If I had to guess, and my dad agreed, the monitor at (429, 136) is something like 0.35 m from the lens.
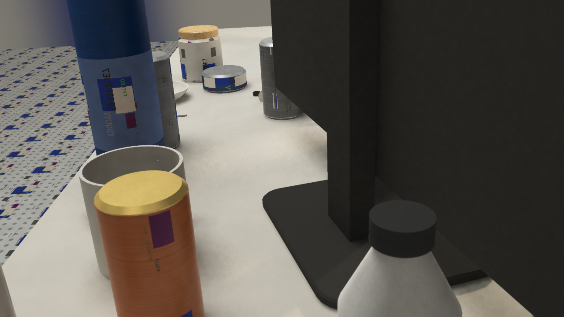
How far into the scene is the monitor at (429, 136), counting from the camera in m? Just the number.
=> 0.402
